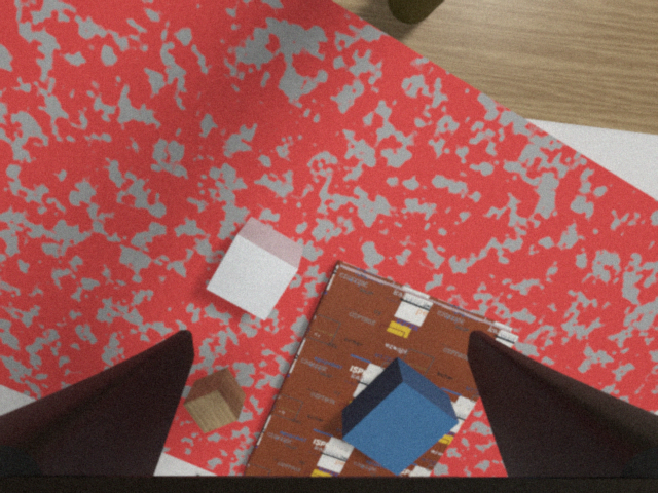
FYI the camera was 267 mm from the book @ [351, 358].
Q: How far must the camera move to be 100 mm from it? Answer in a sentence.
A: That would be 167 mm.
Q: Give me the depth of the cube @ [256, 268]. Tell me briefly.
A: Depth: 221 mm.
